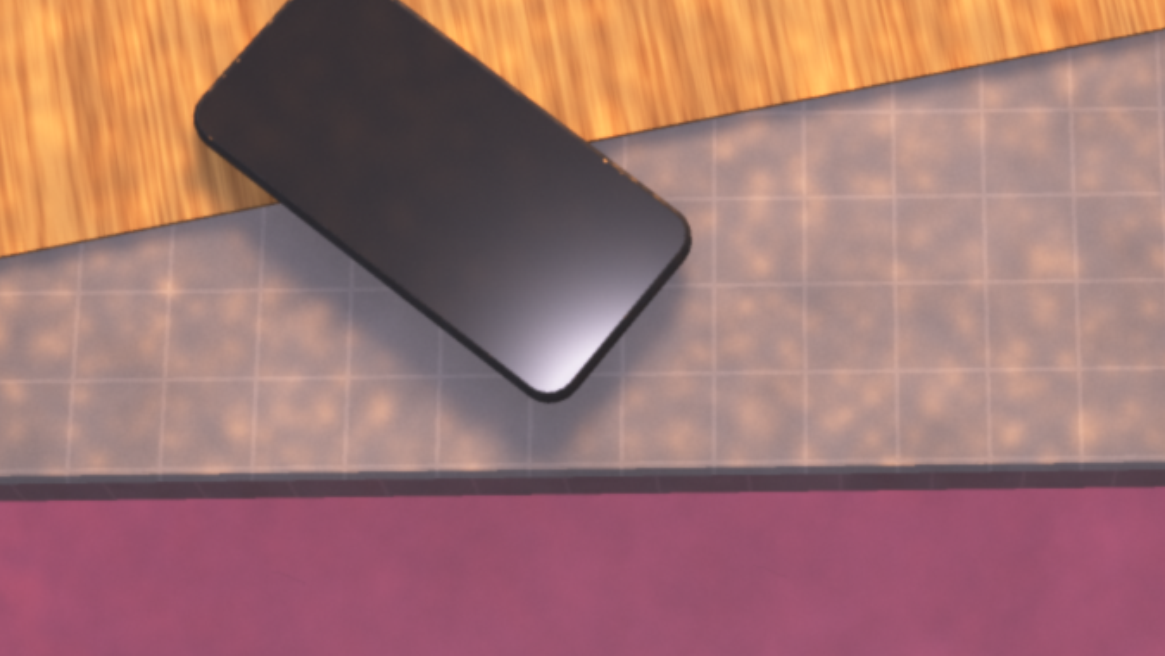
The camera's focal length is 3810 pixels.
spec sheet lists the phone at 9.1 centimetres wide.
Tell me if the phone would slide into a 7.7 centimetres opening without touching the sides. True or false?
False.
